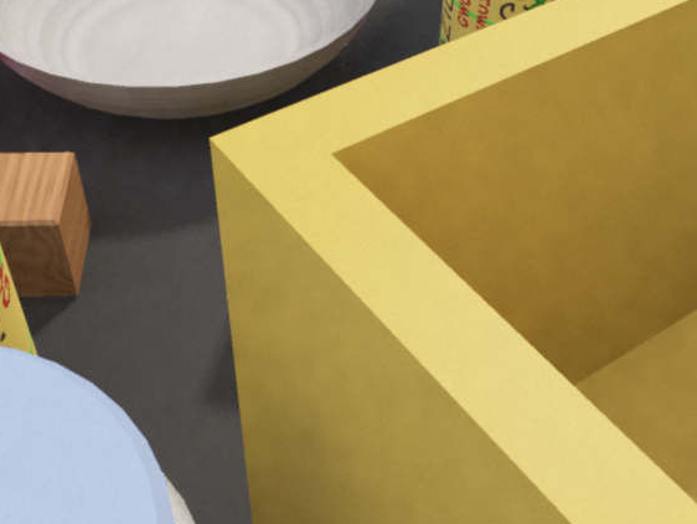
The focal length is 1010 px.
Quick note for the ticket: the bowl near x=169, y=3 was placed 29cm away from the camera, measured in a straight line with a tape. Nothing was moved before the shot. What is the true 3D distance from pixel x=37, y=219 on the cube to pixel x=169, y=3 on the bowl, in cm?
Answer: approximately 11.2cm
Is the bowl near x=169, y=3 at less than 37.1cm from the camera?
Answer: yes
